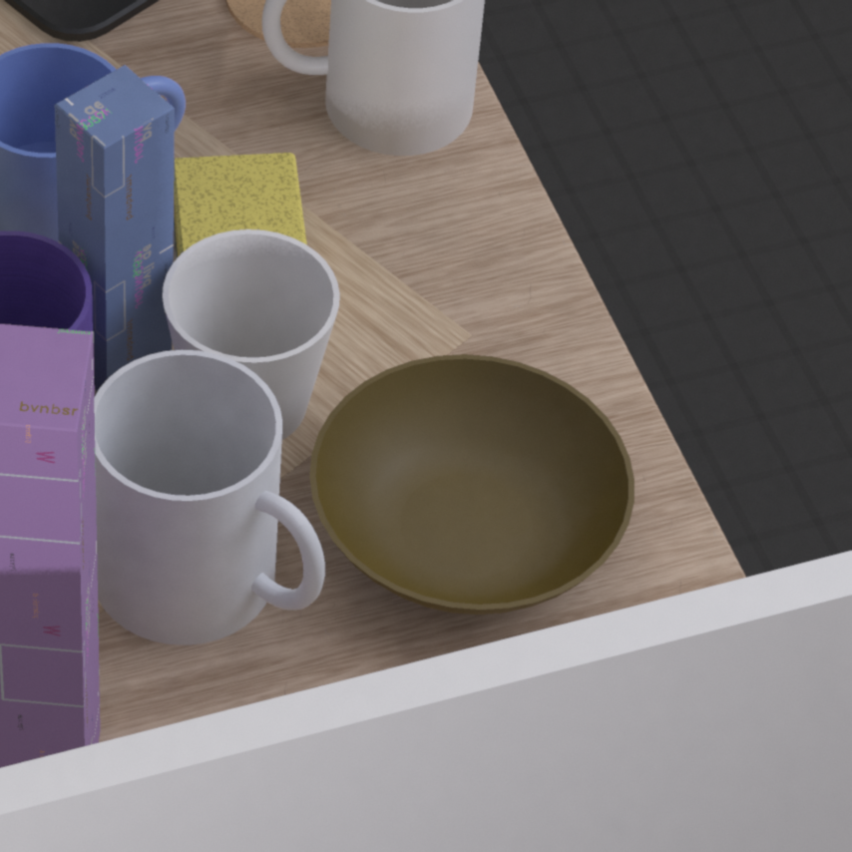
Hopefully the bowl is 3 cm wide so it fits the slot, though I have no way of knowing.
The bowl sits 168 cm from the camera.
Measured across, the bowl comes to 16 cm.
